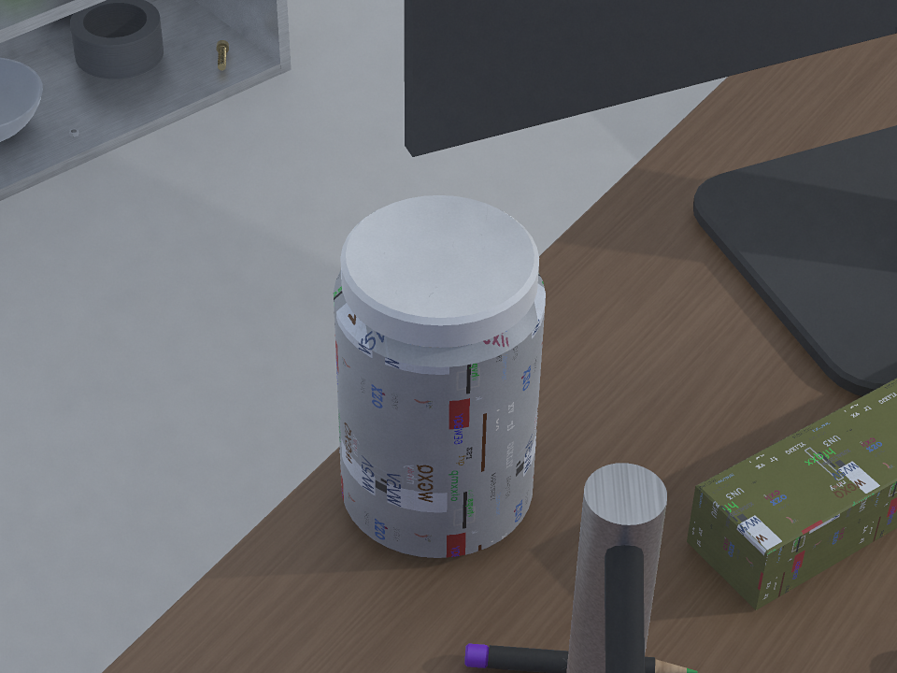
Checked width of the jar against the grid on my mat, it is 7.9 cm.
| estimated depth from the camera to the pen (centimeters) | 69.7 |
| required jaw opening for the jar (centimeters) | 7.9 |
